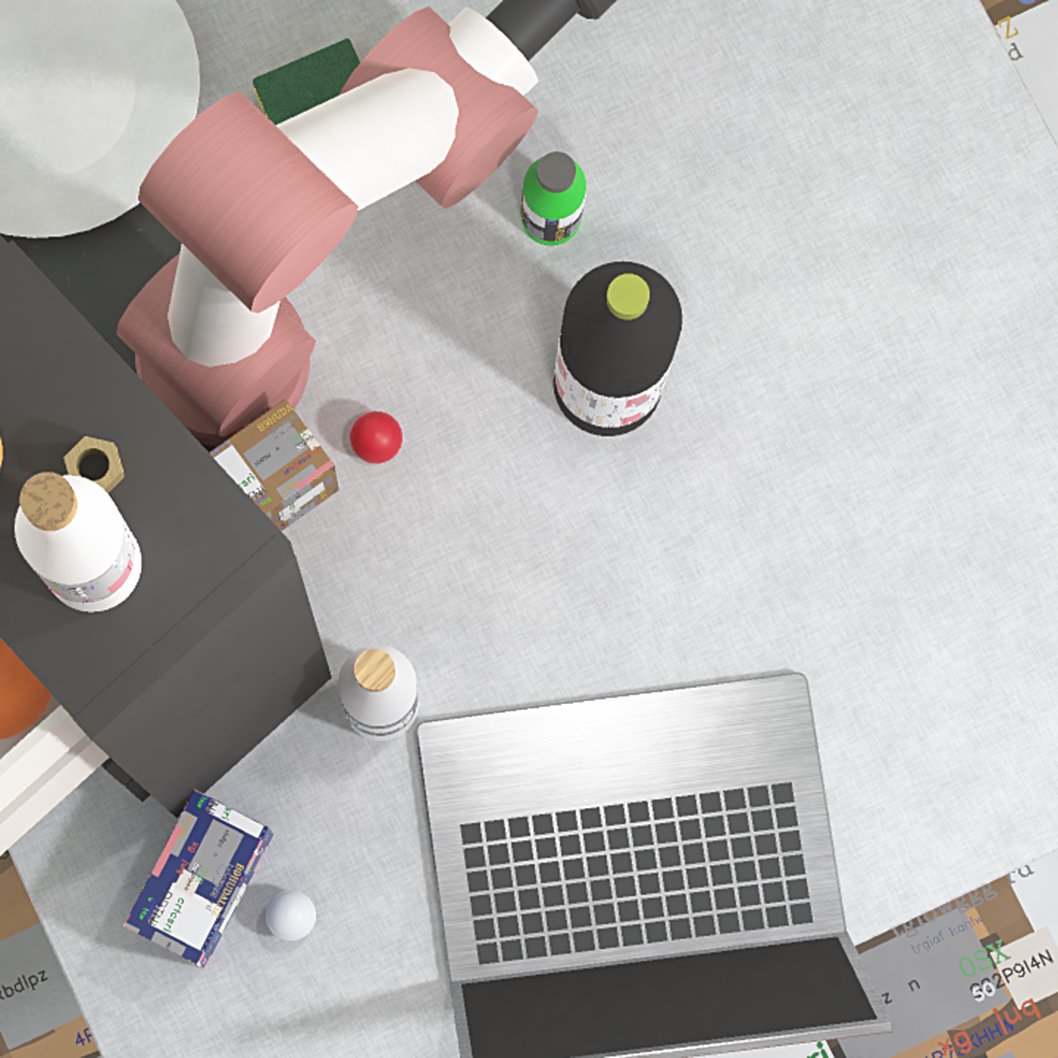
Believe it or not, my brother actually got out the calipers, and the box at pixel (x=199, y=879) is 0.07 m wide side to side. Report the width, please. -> 0.07 m.
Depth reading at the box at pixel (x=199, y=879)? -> 2.59 m.
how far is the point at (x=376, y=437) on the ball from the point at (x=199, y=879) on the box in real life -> 0.39 m.
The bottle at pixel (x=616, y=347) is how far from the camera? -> 2.45 m.
